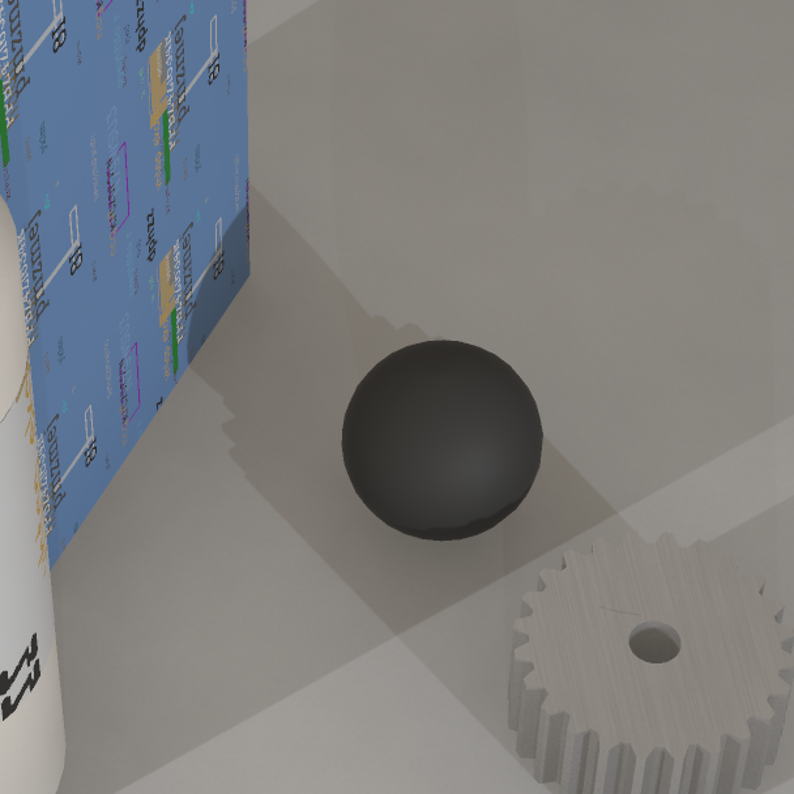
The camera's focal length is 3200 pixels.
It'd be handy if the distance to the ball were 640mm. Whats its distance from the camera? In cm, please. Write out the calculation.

True span ≈ 3.9 cm
Endpoints: (342, 440), (542, 440)
Span in the image = 542 - 342 = 200 px
Distance = focal length * true span / span in the image = 3200 * 3.9 / 200 = 62.4 cm
